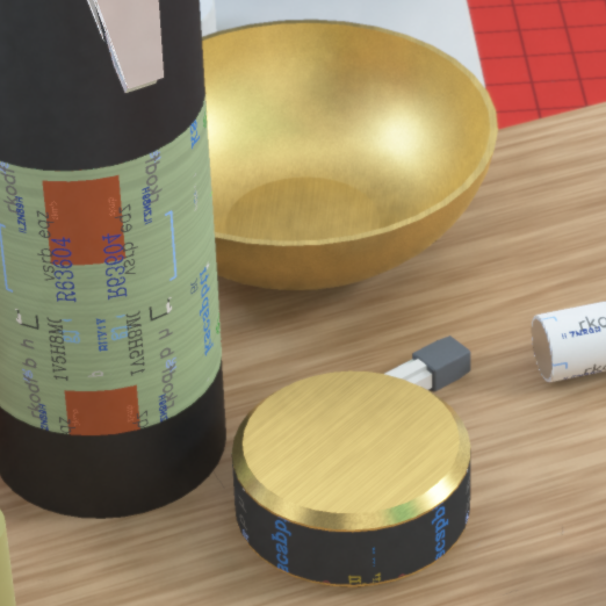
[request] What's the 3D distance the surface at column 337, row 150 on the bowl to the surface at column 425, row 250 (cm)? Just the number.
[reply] 7
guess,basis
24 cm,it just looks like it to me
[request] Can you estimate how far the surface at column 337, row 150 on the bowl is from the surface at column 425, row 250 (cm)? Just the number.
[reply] 7
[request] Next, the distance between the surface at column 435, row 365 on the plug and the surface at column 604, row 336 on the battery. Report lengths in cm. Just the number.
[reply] 6
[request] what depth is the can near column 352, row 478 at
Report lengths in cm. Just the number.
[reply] 100
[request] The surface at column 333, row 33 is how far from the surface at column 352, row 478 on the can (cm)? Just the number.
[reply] 27
